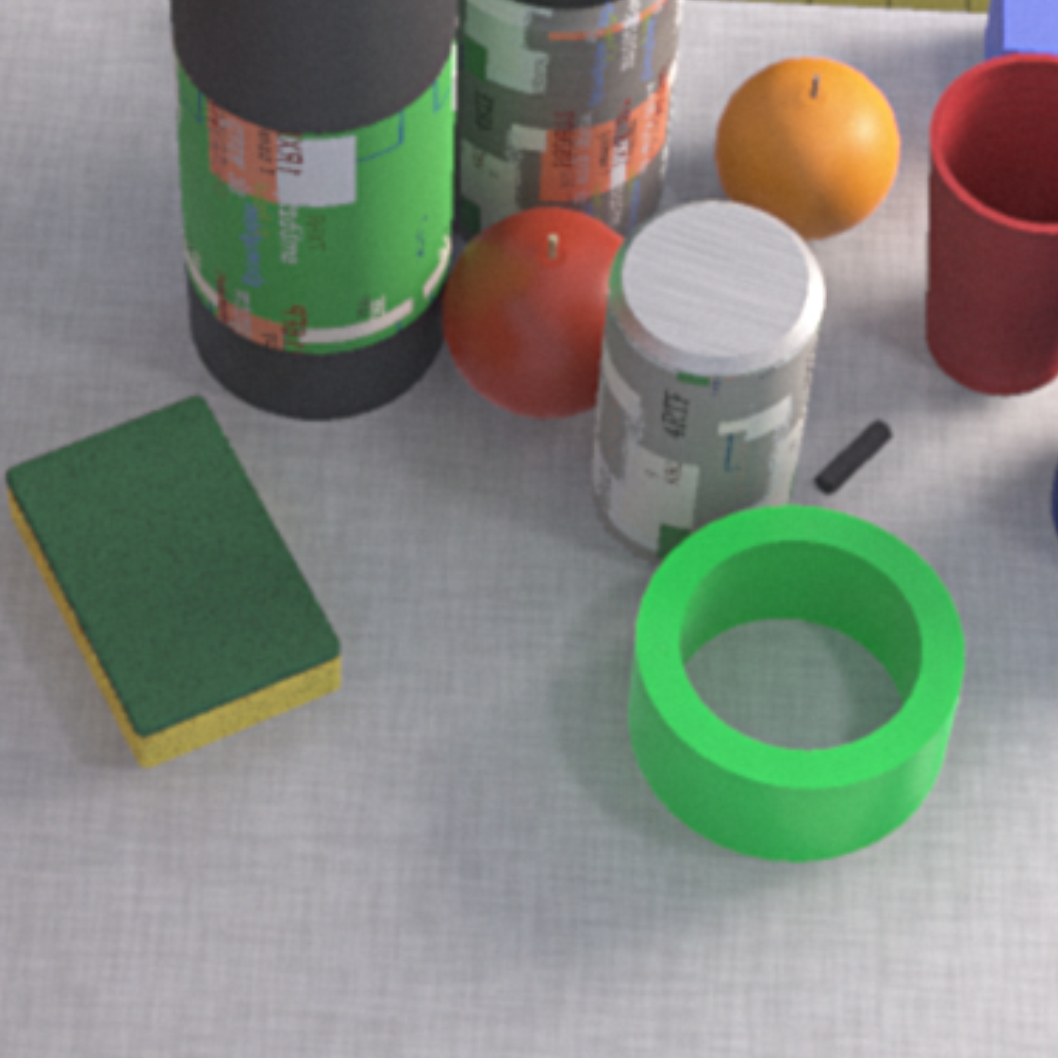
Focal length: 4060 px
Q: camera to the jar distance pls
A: Estimated at 1.28 m.
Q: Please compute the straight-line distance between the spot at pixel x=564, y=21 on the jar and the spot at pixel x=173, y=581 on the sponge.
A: My estimate is 0.22 m.
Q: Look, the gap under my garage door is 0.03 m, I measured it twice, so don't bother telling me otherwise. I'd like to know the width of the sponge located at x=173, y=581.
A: Maybe 0.07 m.
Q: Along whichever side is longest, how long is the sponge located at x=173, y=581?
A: Roughly 0.11 m.
